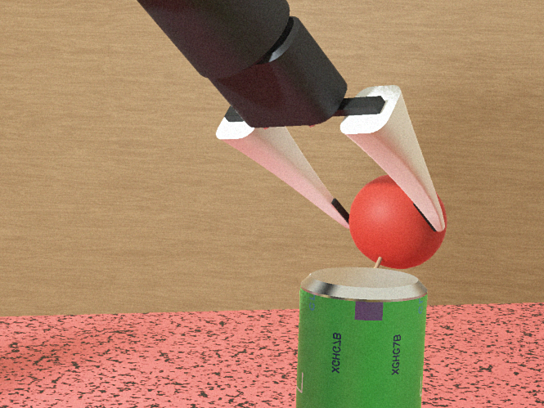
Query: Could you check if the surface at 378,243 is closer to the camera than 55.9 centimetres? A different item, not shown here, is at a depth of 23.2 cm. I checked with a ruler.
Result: no
